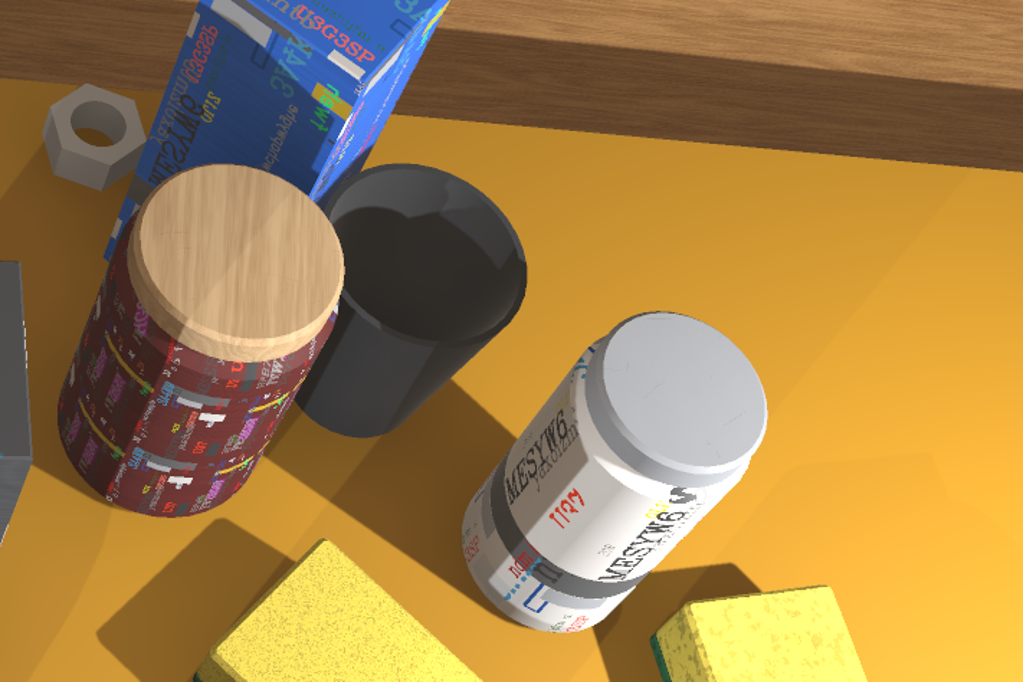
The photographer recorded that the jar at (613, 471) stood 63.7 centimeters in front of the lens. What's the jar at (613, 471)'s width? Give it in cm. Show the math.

Distance ≈ 63.7 cm (from the question)
Endpoints: (544, 405), (681, 539)
Span in pixels = √((681 − 544)² + (539 − 405)²) = 192 px
Focal length ≈ 2090 px
True span = distance × span in pixels ÷ focal length = 63.7 × 192 ÷ 2090 = 5.9 cm
